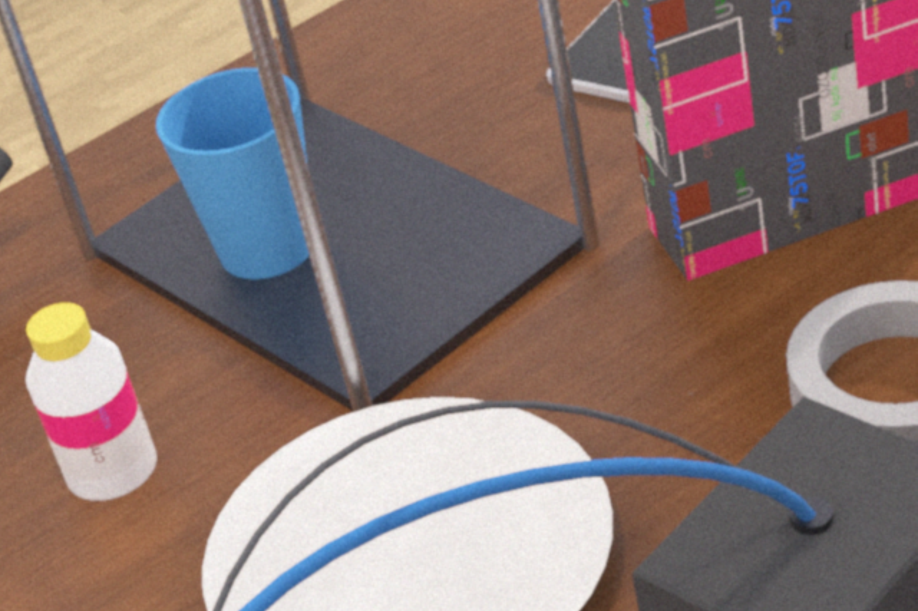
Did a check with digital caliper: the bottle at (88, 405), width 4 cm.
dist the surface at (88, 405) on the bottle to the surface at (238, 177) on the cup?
Straight line: 13.7 cm.

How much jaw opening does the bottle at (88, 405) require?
4 cm wide.

